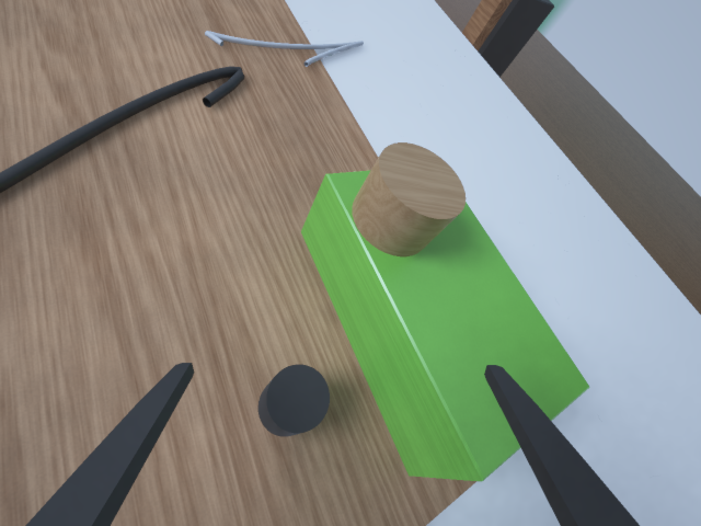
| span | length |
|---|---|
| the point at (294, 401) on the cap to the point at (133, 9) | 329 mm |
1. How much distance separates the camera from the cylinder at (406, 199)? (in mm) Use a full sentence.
The cylinder at (406, 199) is at a depth of 134 mm.
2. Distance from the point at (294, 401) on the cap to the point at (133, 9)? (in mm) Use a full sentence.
The segment joining the point at (294, 401) on the cap and the point at (133, 9) has a length of 329 mm.
